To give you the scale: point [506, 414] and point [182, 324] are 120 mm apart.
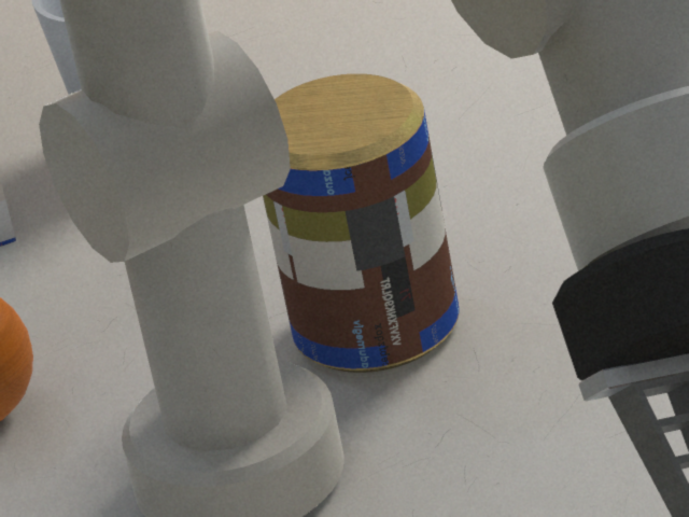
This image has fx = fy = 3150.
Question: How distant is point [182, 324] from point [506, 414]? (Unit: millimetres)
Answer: It comes to 120 mm.

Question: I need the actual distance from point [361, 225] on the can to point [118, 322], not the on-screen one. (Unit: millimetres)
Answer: It comes to 122 mm.

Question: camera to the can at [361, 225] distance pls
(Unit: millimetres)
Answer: That's 992 mm.

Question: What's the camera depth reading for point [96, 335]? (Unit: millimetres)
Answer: It's 1072 mm away.

